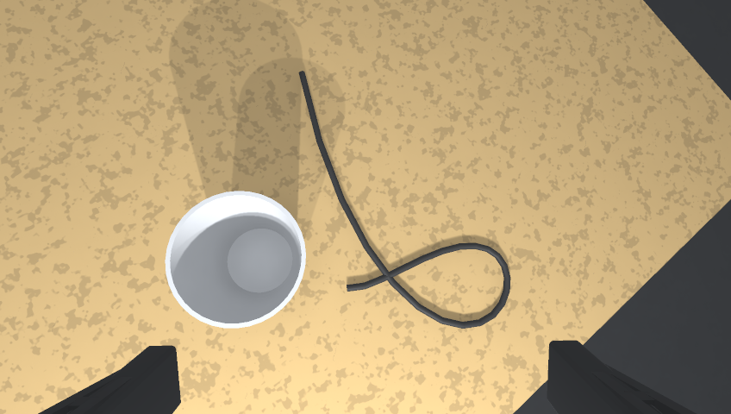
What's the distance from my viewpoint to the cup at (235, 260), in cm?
Approximately 32.5 cm.
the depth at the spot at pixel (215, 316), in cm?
Approximately 24.2 cm.
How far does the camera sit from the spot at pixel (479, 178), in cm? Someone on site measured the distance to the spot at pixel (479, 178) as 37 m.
About 36.8 cm, going by the photo. Is 37 m a typo?
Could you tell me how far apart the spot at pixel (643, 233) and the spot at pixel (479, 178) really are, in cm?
Approximately 18.4 cm.
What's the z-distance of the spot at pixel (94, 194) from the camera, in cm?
Approximately 32.5 cm.
